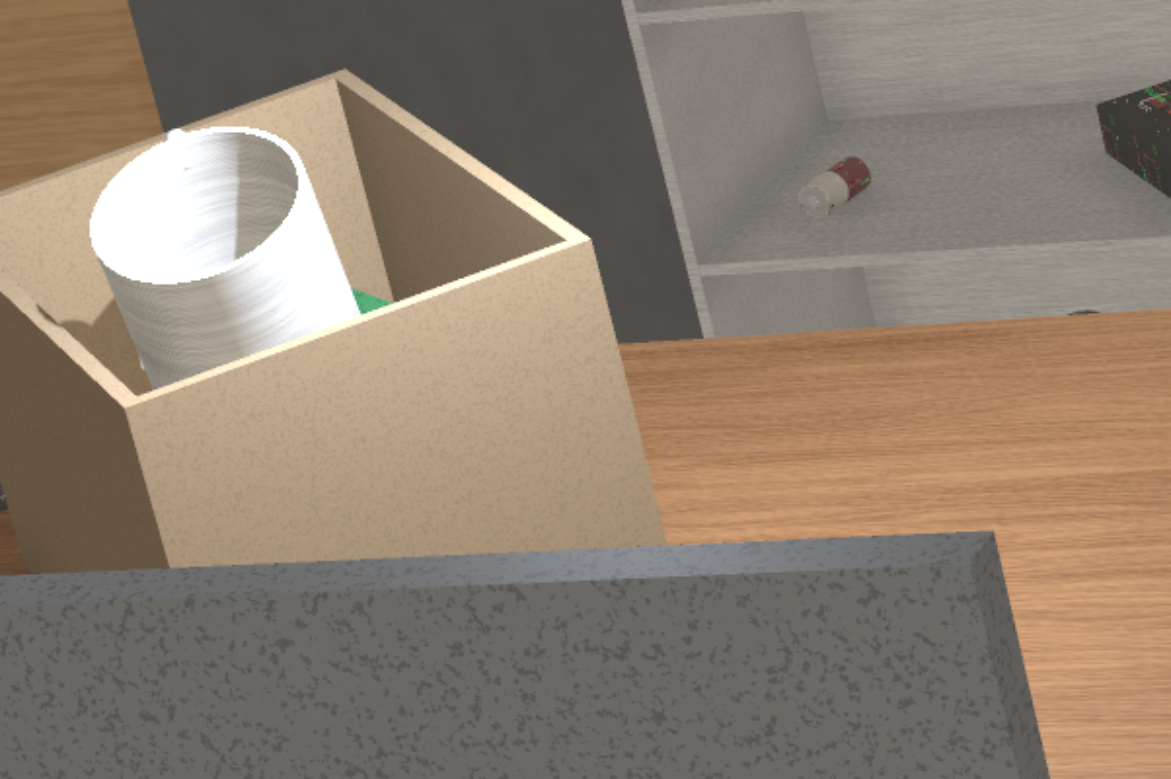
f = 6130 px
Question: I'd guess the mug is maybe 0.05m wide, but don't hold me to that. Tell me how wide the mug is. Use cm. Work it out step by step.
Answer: Depth ≈ 245.3 cm
Endpoints: (109, 283), (316, 203)
Span in pixels = sqrt((316 - 109)^2 + (283 - 203)^2) = 222 px
Physical span = depth * span in pixels / focal length = 245.3 * 222 / 6130 = 8.9 cm
